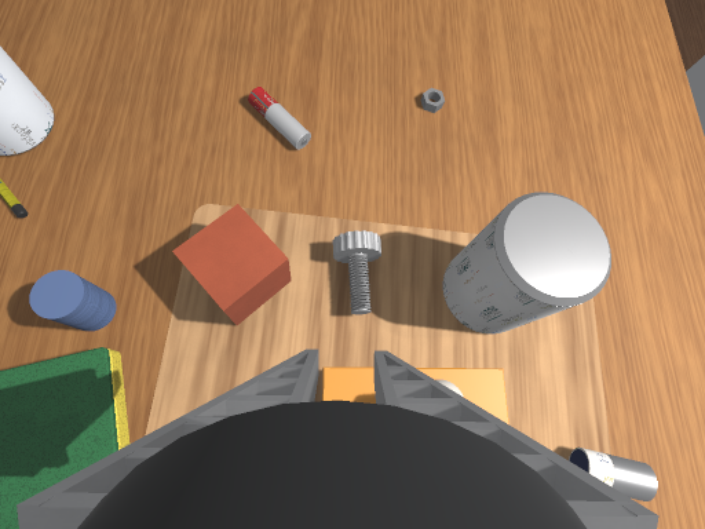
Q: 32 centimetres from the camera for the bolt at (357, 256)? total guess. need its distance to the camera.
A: 32.4 centimetres
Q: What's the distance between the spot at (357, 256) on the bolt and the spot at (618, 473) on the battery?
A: 24 centimetres
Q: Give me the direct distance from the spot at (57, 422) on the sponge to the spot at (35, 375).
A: 3.5 centimetres
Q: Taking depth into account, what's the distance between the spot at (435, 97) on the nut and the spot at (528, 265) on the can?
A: 23.4 centimetres
